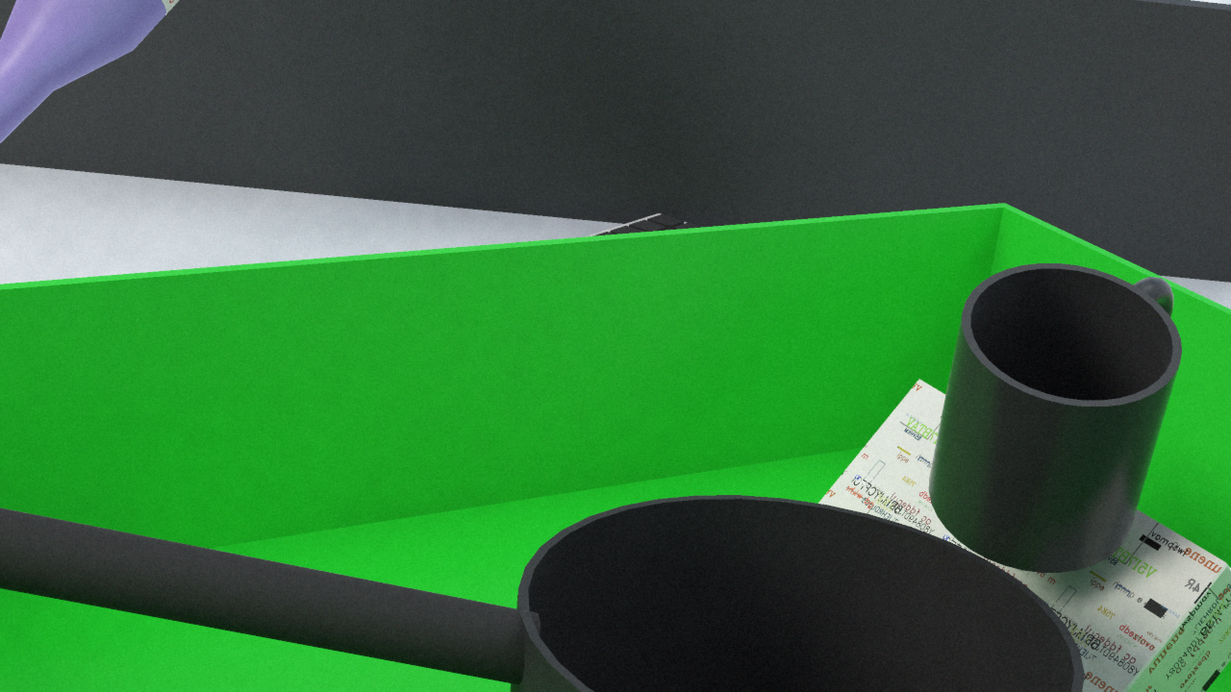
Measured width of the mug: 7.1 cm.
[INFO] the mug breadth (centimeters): 7.1
